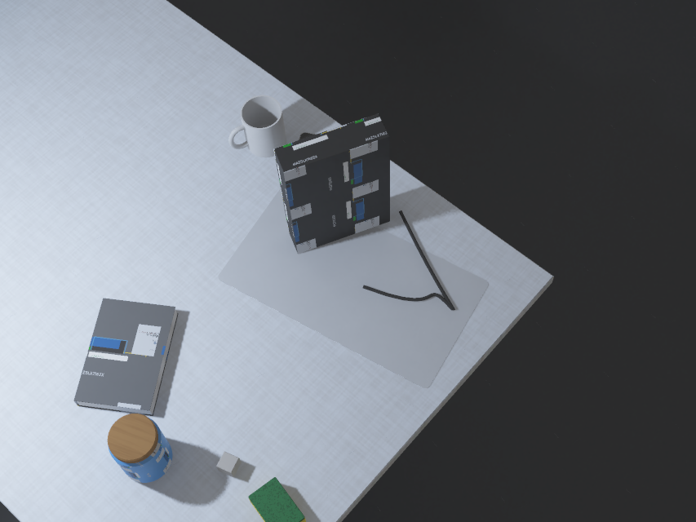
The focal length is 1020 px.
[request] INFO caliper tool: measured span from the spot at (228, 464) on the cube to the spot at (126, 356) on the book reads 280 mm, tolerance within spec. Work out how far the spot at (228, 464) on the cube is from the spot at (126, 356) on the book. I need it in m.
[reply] 0.28
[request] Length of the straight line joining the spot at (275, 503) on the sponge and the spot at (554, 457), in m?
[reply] 1.12
